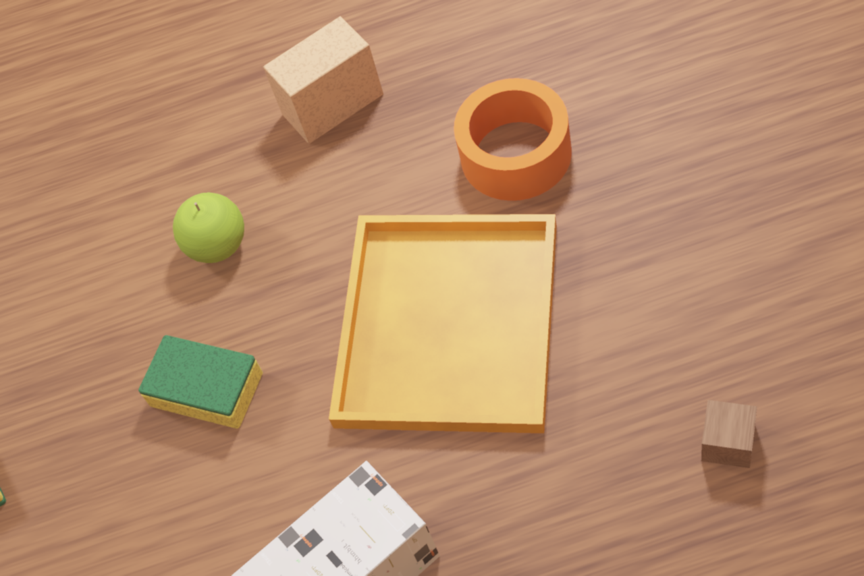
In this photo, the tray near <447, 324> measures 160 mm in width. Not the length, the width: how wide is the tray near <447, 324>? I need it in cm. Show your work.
Physical size = 16.0 cm (from the question)
Answer: 16.0 cm
